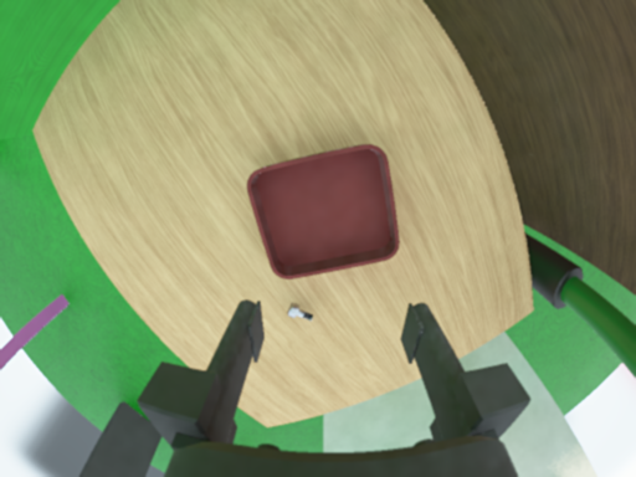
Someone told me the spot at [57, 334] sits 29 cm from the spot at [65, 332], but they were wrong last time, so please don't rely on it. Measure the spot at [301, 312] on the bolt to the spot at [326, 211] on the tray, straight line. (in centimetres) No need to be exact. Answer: Between the spot at [301, 312] on the bolt and the spot at [326, 211] on the tray, the distance is 13 cm.
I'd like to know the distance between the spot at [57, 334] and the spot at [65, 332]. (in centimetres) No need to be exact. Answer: Taking depth into account, the spot at [57, 334] and the spot at [65, 332] are 22 cm apart.
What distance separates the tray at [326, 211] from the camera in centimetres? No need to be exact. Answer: The z-distance from the camera to the tray at [326, 211] is 28 cm.
